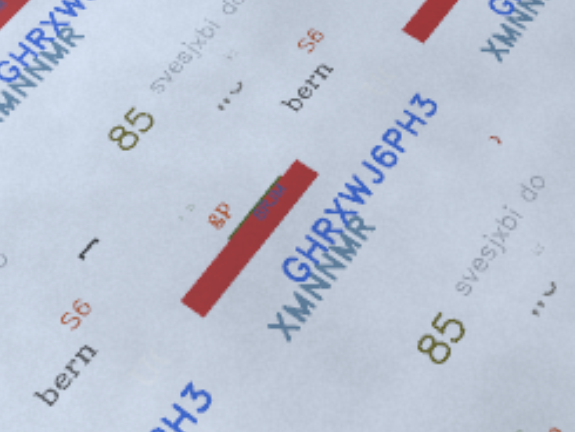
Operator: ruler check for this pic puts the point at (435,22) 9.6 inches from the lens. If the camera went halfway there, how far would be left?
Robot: 4.8 inches
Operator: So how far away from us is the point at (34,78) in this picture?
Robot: about 9.4 inches
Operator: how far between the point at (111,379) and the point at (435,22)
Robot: about 4.8 inches
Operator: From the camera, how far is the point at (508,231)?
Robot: about 8.7 inches
